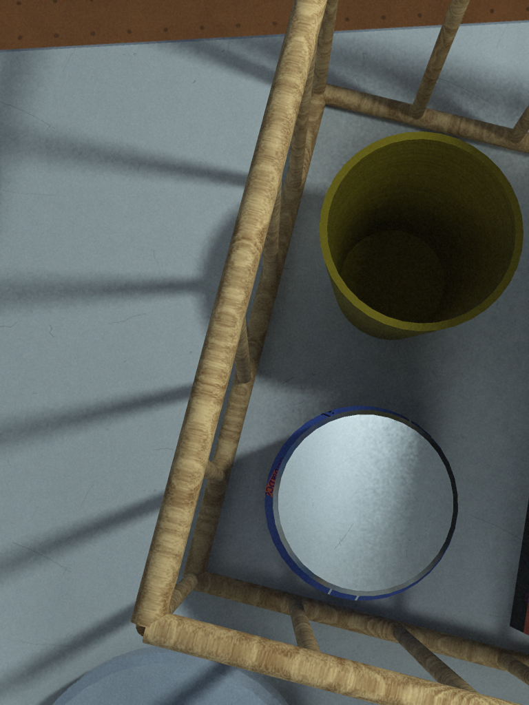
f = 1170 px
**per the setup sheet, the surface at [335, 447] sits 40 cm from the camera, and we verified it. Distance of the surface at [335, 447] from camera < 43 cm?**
yep

